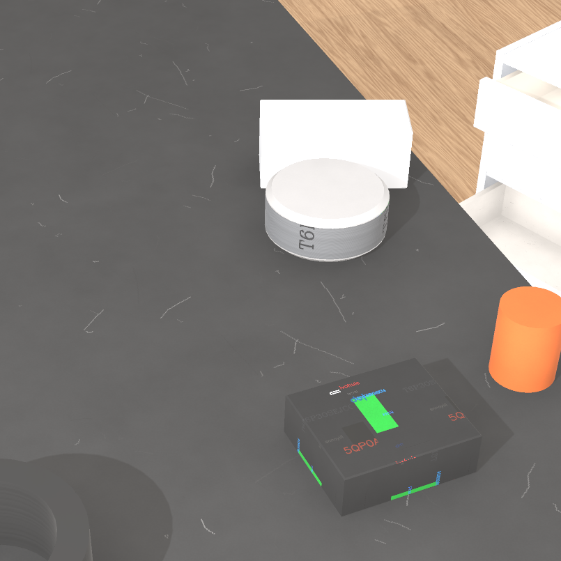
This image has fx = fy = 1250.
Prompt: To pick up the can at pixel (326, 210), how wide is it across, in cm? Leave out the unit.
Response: 8.3

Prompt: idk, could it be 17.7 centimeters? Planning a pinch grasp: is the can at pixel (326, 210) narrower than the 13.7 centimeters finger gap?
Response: Yes.

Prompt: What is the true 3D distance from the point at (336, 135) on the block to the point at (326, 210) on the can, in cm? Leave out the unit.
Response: 8.1

